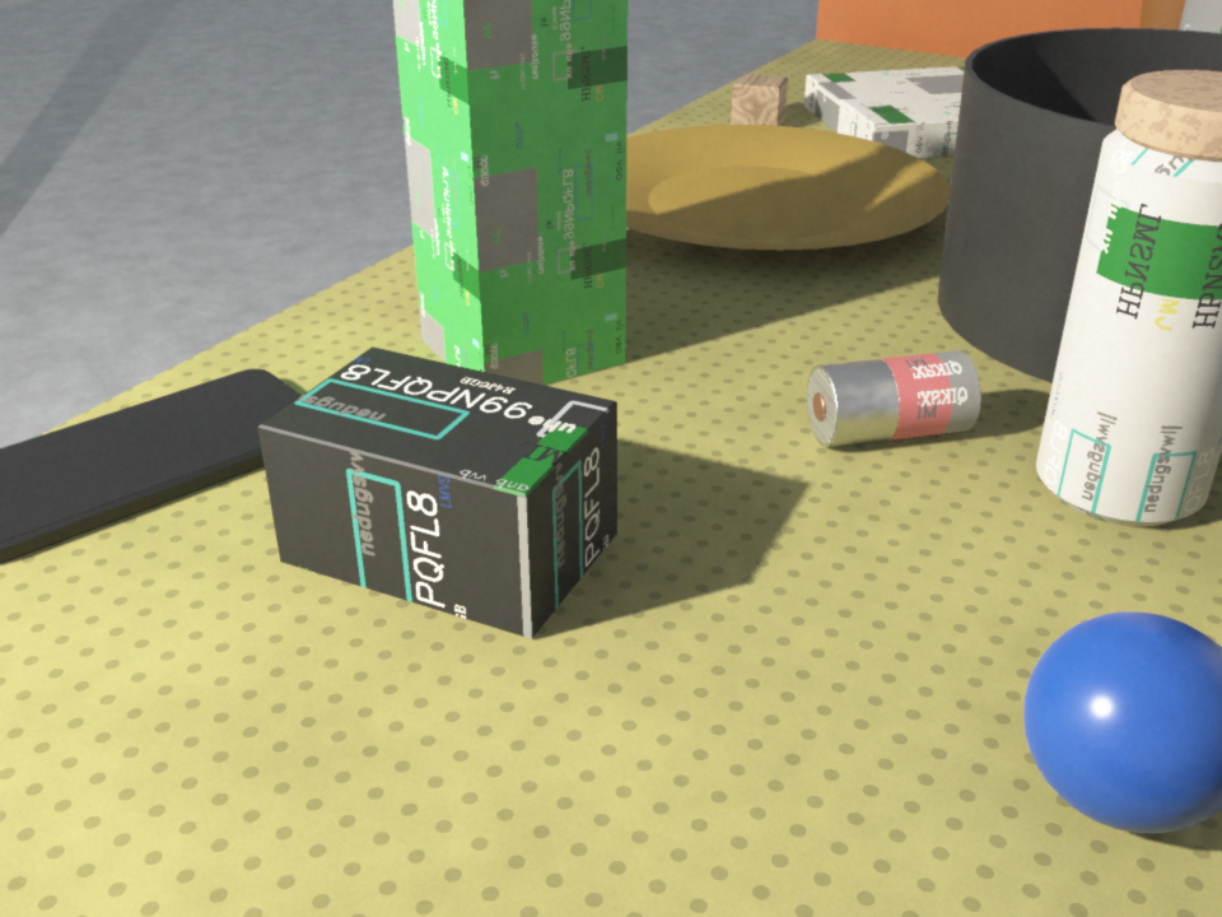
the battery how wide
3.2 centimeters
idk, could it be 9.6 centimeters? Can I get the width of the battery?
3.2 centimeters
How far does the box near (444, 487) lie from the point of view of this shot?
38.3 centimeters
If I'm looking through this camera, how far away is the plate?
76 centimeters
